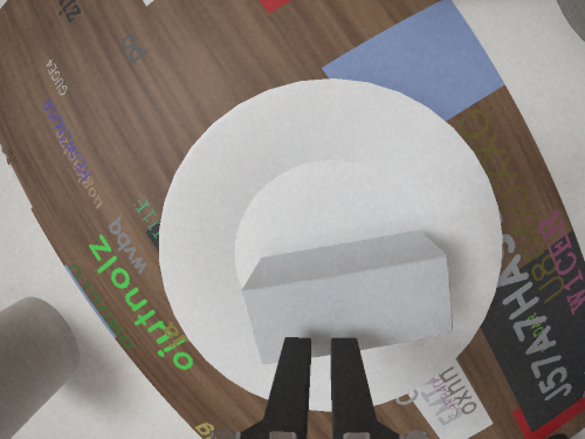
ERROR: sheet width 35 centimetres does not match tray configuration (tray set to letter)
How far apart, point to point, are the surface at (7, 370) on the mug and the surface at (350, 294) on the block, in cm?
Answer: 19.2 centimeters.
